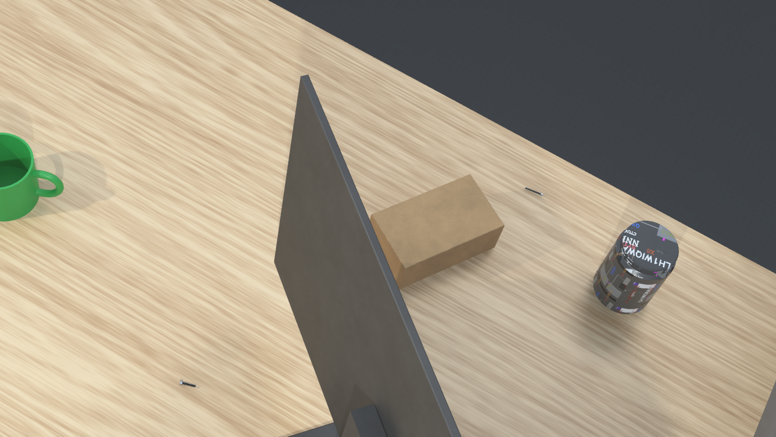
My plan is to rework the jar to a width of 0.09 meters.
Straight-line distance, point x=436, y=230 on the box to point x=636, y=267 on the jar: 0.26 meters.
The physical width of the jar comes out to 0.08 meters.
